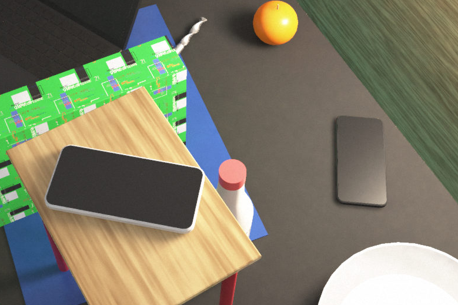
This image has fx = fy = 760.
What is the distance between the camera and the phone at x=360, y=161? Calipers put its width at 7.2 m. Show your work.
7.2 m can't be right, so I'll go by the picture.
Physical size ≈ 7.2 cm
Endpoints: (336, 161), (385, 161)
Size in pixels = 385 - 336 = 49 px
Distance from the camera = focal length × physical size / size in pixels = 760 × 7.2 / 49 = 111.7 cm
